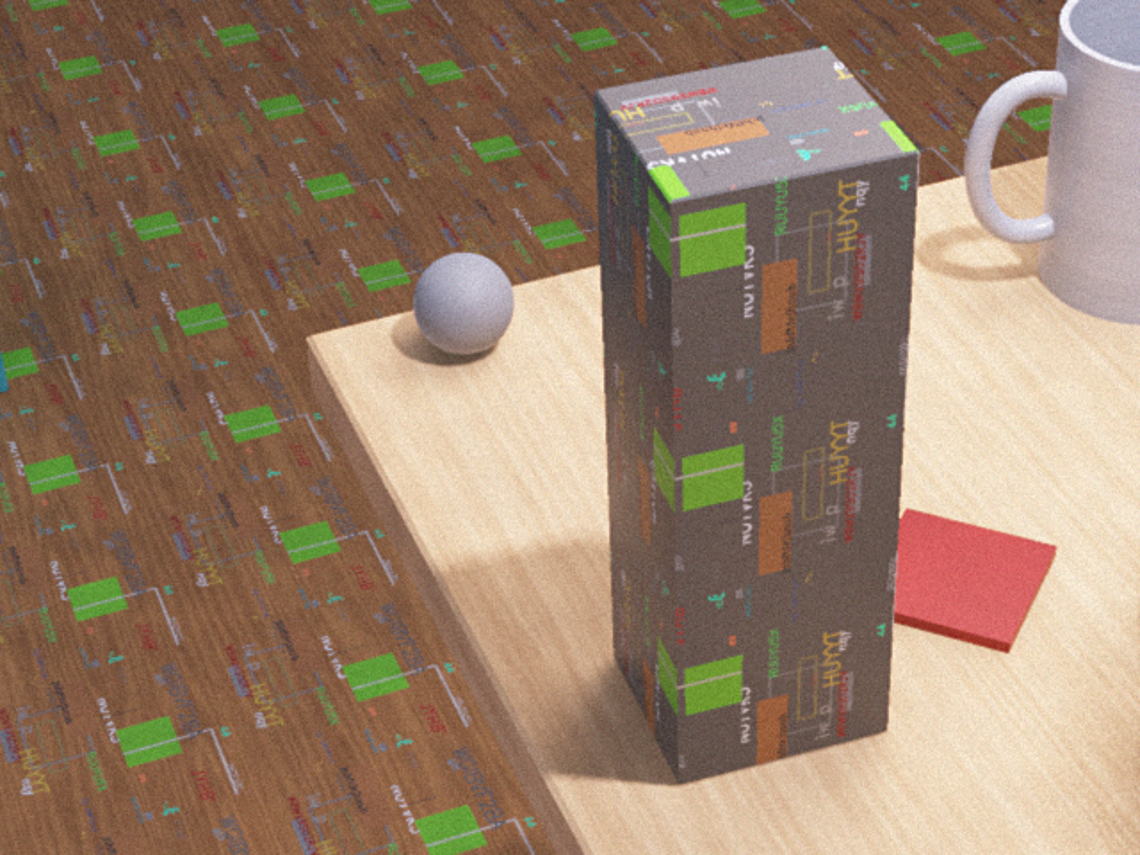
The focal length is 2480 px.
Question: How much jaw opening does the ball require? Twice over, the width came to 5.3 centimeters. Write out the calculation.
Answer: Real size = 5.3 cm (as stated)
No estimate is needed, so the answer is 5.3 cm.
